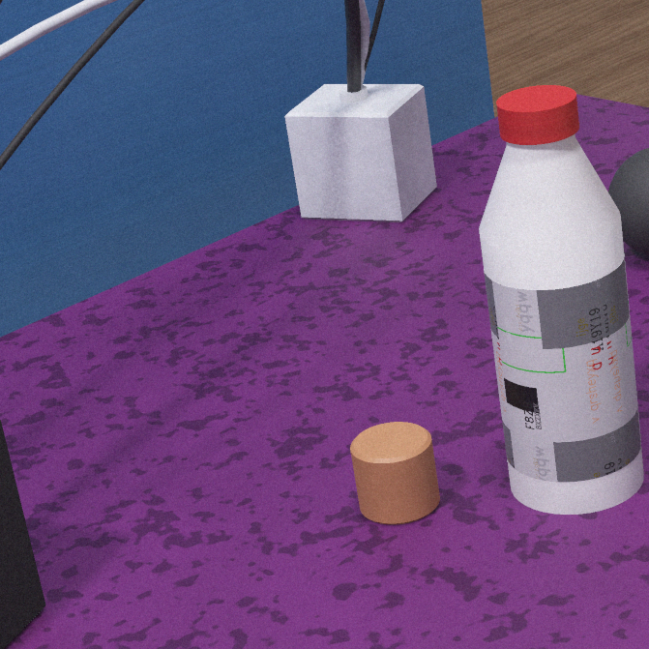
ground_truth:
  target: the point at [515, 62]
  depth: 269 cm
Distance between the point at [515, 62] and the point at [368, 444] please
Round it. Straight line: 213 cm.
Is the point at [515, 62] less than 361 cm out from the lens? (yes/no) Yes.
